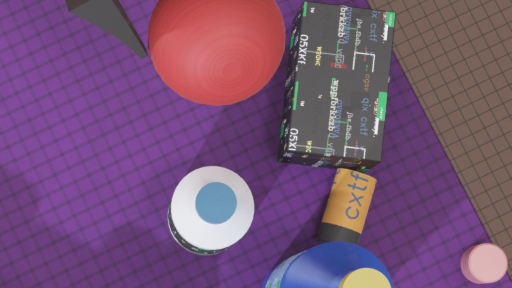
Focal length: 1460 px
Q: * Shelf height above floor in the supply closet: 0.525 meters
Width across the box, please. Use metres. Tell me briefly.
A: Just about 0.085 meters.
